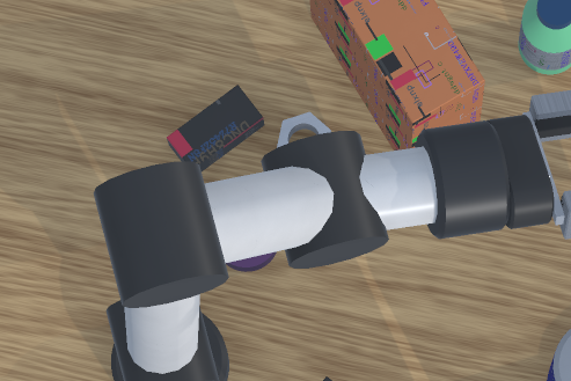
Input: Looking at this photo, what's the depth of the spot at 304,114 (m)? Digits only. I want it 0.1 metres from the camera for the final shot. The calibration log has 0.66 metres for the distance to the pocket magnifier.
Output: 2.52
